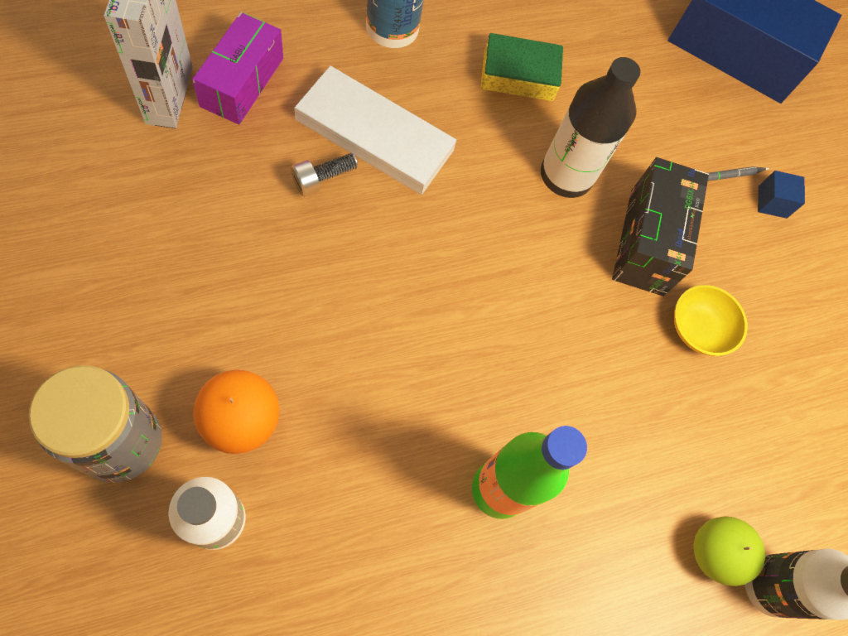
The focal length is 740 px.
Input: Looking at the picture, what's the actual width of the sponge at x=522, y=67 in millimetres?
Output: 98 millimeters.
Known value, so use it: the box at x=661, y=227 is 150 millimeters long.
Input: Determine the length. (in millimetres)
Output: 150 millimeters.
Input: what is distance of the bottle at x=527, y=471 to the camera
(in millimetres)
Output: 614 millimeters.
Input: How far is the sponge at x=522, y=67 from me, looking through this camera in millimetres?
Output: 936 millimeters.
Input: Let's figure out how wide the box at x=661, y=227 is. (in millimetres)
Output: 90 millimeters.
